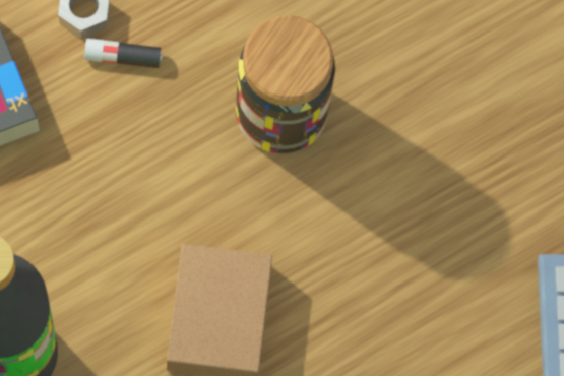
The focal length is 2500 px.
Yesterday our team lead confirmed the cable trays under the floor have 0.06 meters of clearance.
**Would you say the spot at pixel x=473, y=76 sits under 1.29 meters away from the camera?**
no

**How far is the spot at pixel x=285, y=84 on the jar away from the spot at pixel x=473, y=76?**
Approximately 0.18 meters.

